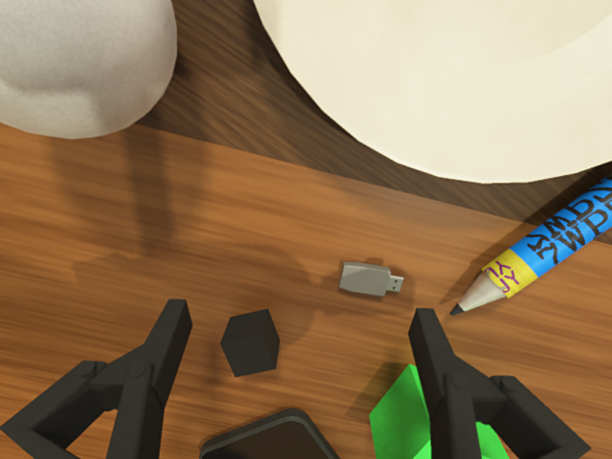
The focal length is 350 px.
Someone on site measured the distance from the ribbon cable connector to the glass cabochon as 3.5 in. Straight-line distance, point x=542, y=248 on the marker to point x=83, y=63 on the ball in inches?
6.6 in
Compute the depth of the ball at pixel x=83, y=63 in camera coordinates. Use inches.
3.3 in
